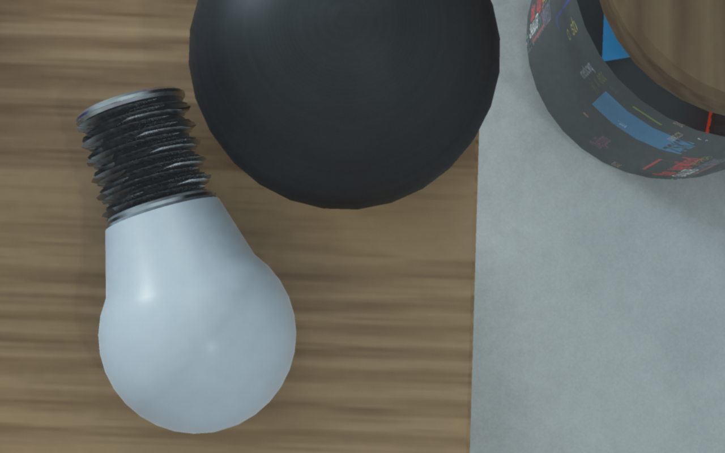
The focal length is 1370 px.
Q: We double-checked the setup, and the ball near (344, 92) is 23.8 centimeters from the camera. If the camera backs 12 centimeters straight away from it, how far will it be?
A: That would be 35.8 centimeters.
